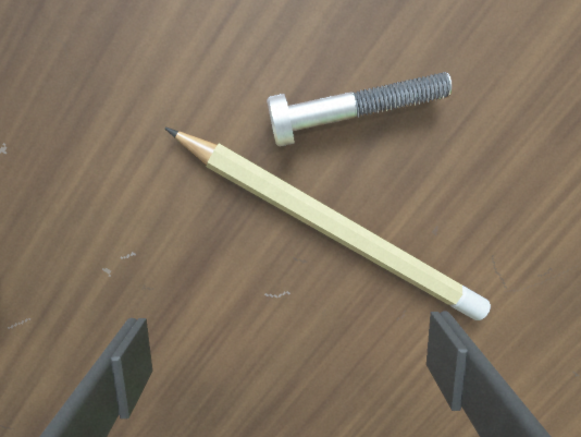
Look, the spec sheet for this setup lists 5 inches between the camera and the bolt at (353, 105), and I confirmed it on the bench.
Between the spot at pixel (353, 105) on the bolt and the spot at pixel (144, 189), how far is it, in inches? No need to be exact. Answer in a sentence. As the crow flies, the spot at pixel (353, 105) on the bolt to the spot at pixel (144, 189) is 3 inches.
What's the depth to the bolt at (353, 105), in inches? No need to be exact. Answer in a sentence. Relative to the camera, the bolt at (353, 105) sits at a depth of 5 inches.
